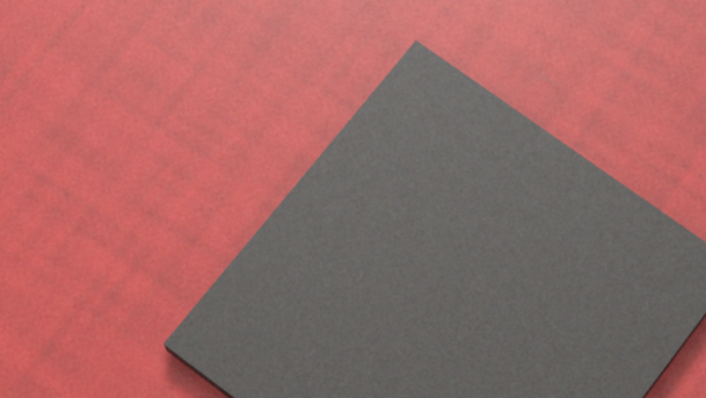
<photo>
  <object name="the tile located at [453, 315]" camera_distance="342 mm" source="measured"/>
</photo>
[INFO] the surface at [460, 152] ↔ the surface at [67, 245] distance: 64 mm
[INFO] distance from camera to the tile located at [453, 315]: 342 mm
